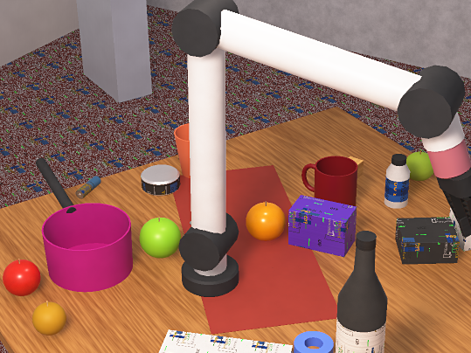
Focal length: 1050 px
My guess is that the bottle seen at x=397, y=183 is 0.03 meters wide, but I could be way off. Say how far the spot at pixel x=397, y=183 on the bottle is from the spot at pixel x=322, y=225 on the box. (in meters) They're about 0.23 meters apart.
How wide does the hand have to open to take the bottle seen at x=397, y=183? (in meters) 0.05 meters or so.
